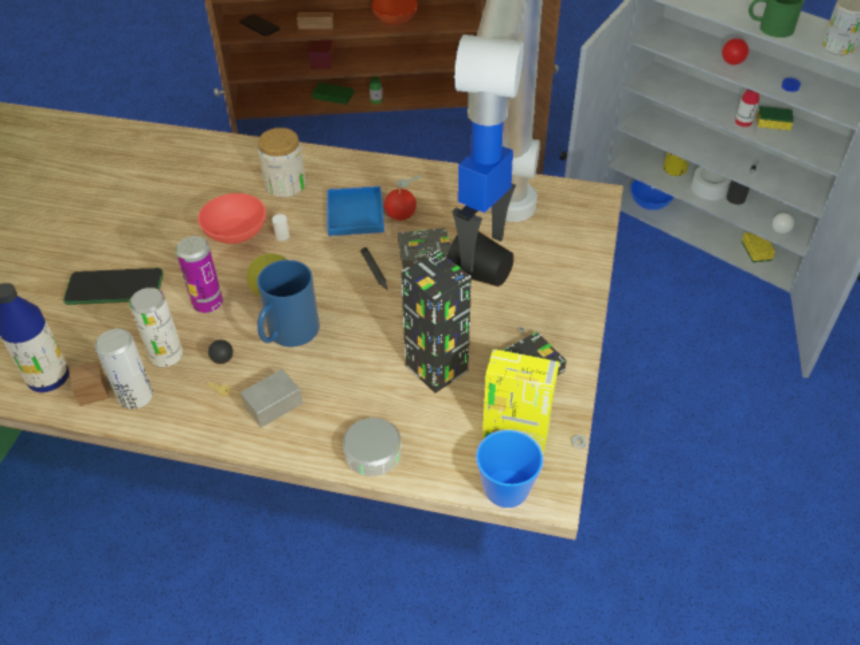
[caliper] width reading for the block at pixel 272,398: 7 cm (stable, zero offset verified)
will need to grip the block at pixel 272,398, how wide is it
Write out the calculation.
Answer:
Physical size = 7.0 cm (from the question)
Answer: 7.0 cm
